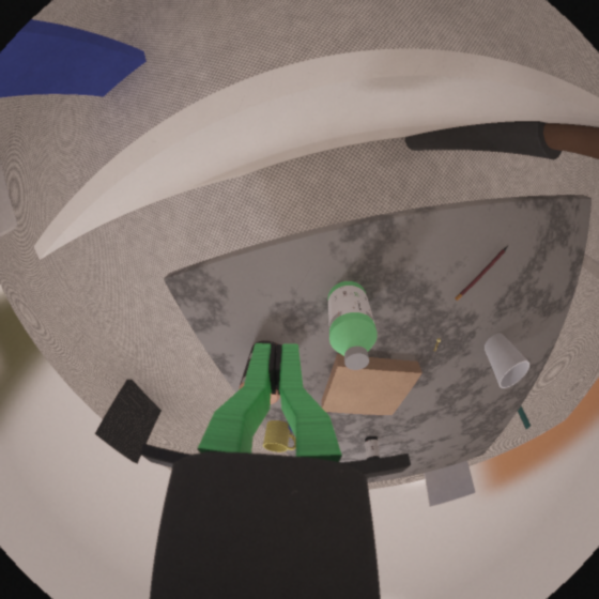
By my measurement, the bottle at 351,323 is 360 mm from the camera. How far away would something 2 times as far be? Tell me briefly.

That would be 720 mm.

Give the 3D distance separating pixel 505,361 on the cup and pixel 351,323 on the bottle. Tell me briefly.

It comes to 451 mm.

